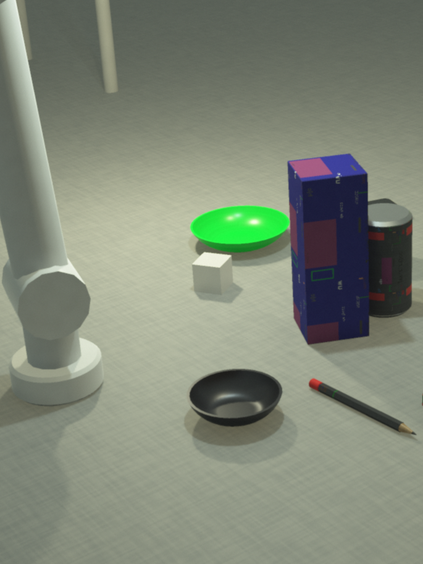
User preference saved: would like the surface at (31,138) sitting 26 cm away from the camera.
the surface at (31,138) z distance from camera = 114 cm.
